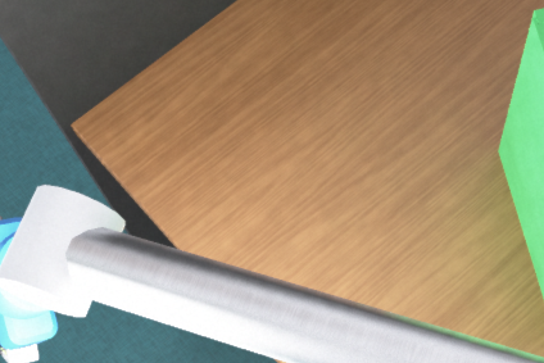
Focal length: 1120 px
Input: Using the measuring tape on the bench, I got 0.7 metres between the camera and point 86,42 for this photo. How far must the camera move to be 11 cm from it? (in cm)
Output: It works out to 59 cm.
